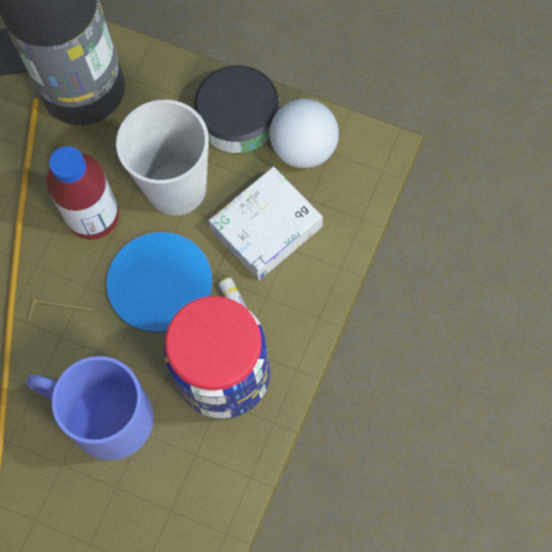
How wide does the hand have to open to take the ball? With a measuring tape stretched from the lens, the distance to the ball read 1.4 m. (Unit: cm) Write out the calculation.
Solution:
Depth = 140.0 cm (as stated)
Edge pixels: (270, 133), (337, 133)
Apparent span = 337 - 270 = 67 px
Focal length: about 1190 px
Real span = depth * apparent span / focal length = 140.0 * 67 / 1190 = 7.9 cm
